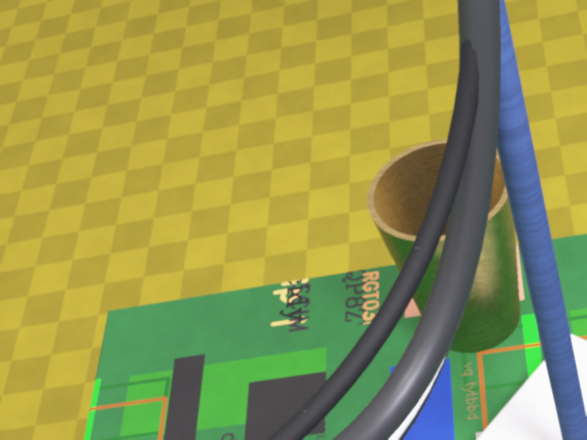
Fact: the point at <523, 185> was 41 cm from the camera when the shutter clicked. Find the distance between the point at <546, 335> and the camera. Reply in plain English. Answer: It's 46.2 cm away.
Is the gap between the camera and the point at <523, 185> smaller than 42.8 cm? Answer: yes
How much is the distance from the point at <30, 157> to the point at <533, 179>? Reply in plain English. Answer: It comes to 157.6 cm.
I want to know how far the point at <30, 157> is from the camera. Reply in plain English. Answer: The depth is 191.2 cm.
